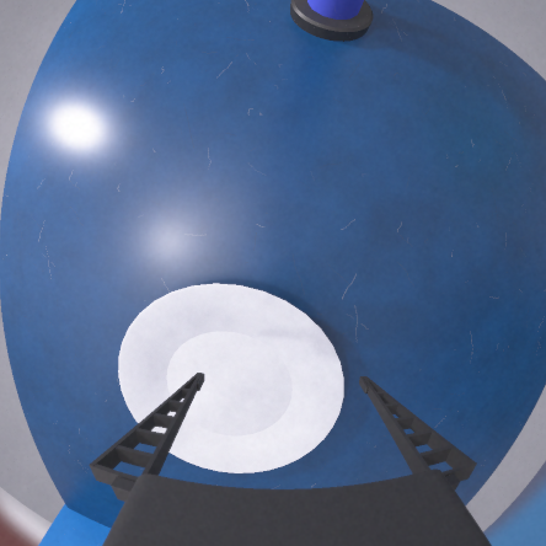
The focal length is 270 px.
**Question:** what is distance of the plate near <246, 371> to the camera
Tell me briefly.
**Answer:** Close to 24.8 centimeters.

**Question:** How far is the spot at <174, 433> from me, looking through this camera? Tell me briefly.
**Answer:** It's 10 centimeters away.

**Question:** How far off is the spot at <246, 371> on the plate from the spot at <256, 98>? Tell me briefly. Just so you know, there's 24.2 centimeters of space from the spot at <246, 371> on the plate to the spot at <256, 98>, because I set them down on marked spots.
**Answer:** Straight line: 24.2 centimeters.

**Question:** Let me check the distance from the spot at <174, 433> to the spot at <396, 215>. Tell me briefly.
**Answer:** Straight line: 22.6 centimeters.

